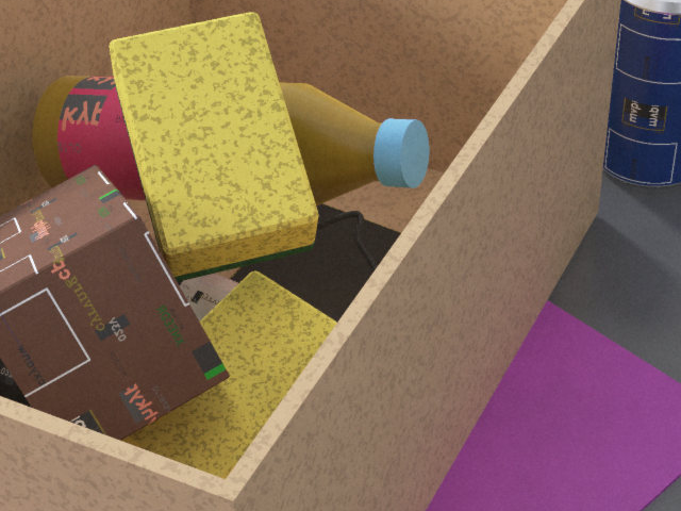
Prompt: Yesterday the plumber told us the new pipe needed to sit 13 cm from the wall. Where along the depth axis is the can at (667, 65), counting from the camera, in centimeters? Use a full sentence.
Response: The distance between the lens and the can at (667, 65) is 77.4 cm.

